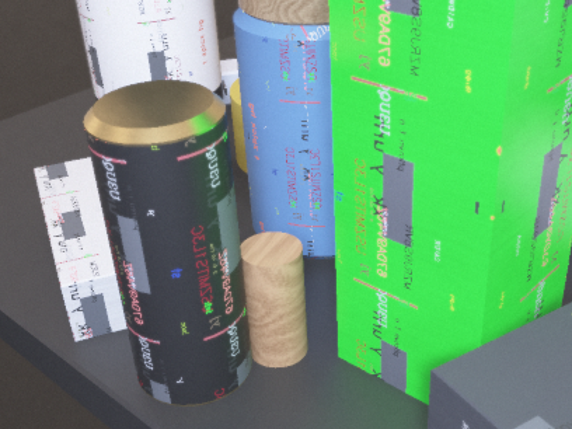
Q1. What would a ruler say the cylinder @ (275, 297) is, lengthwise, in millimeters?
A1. 63mm

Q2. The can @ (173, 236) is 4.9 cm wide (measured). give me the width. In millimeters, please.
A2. 49mm

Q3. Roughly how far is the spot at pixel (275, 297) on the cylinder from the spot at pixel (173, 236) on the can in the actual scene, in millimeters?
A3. 66mm

